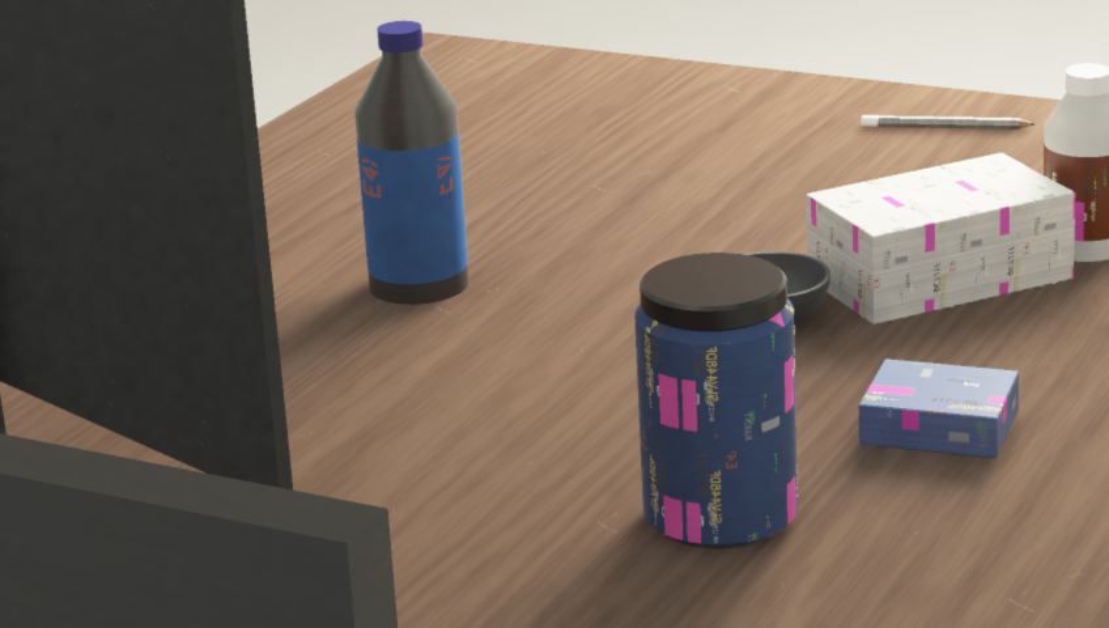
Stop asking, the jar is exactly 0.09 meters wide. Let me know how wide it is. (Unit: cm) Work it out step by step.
True size ≈ 9.0 cm (as stated)
No estimate is needed, so the answer is 9.0 cm.
